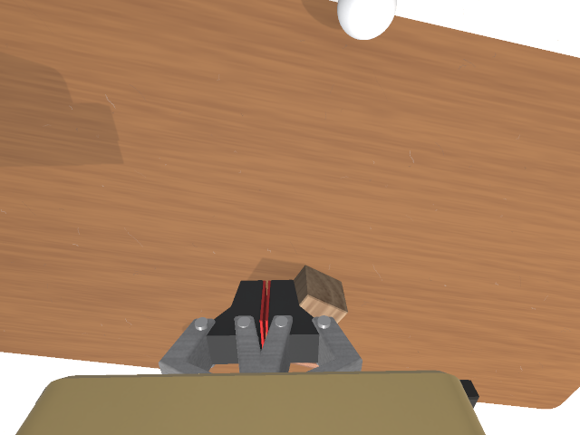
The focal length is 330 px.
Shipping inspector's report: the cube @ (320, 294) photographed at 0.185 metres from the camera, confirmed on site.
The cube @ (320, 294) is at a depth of 0.185 metres.
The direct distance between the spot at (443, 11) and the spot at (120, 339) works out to 0.267 metres.
